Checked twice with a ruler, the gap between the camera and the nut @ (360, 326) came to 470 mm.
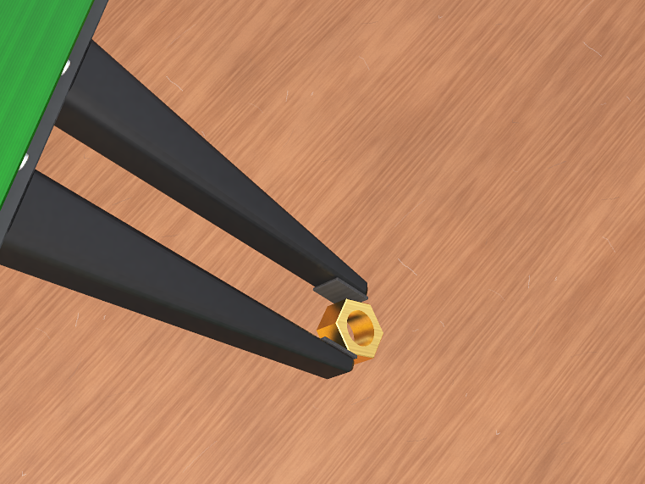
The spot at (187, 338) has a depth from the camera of 713 mm.
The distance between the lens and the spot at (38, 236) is 354 mm.
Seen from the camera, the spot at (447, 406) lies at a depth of 695 mm.
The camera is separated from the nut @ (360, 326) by 470 mm.
